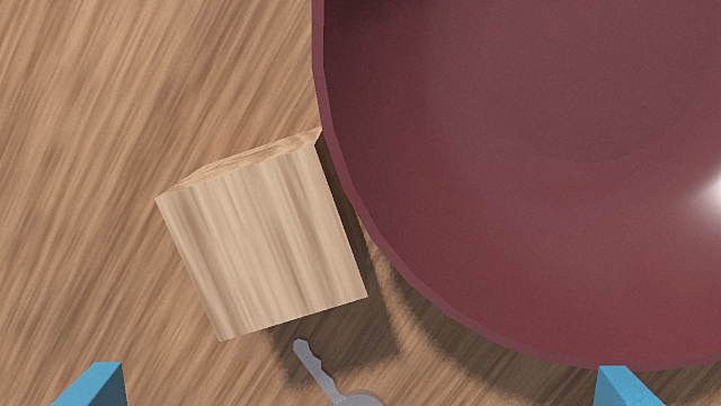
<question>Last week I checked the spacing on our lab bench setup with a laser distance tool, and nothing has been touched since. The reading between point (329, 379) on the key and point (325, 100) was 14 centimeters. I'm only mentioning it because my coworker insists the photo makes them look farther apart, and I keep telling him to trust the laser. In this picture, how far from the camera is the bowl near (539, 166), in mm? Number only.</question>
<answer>207</answer>
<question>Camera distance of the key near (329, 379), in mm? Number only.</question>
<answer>235</answer>
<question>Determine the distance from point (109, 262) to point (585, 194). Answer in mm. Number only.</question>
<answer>203</answer>
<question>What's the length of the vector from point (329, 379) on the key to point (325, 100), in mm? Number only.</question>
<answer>140</answer>
